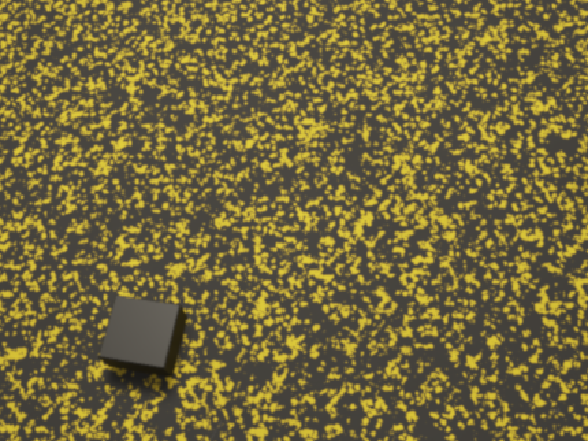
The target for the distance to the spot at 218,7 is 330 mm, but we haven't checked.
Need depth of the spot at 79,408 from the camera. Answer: about 313 mm
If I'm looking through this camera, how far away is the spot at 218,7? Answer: about 412 mm
